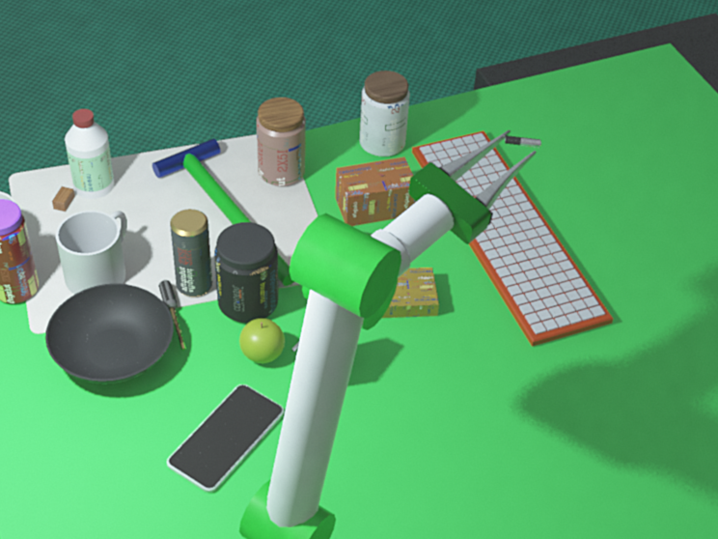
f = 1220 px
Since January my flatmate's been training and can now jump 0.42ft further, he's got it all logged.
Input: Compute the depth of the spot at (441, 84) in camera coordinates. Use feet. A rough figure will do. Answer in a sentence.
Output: The depth is 11ft.
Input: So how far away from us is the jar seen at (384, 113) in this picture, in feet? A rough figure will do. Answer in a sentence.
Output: It's about 6ft away.
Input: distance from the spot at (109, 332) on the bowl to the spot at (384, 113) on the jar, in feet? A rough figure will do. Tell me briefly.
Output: Somewhere around 2ft.
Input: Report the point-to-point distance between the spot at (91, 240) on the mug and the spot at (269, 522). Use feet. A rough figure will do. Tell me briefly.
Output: Around 2ft.
